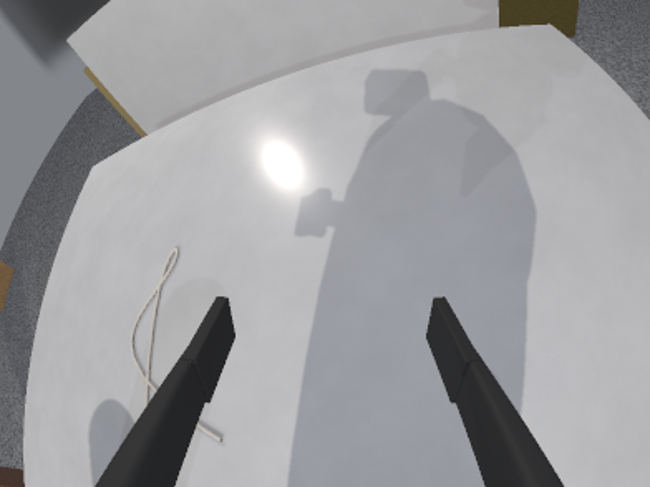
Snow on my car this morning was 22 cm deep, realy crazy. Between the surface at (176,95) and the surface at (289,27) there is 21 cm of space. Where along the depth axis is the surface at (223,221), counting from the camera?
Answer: 20 cm.
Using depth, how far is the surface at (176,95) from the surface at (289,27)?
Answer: 21 cm.
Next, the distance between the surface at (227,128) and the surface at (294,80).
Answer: 8 cm.
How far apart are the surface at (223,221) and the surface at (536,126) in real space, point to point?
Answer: 22 cm.
